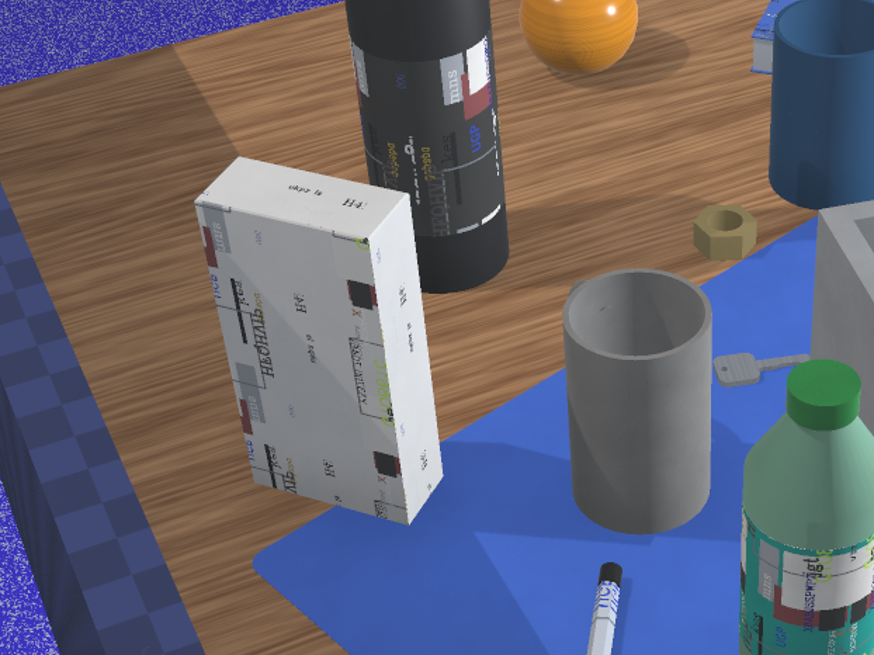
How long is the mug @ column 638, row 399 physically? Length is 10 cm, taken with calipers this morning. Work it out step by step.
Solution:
Physical size ≈ 10.0 cm (as stated)
No estimate is needed, so the answer is 10.0 cm.
